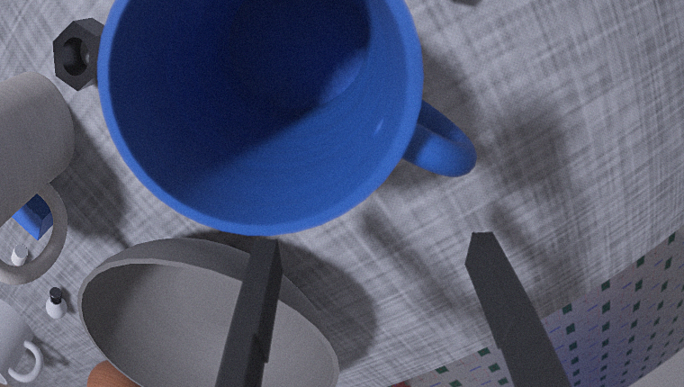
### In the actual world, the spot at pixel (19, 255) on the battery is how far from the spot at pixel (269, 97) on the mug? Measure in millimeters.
261

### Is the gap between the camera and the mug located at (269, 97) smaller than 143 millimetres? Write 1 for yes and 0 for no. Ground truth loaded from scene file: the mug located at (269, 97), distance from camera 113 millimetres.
1.

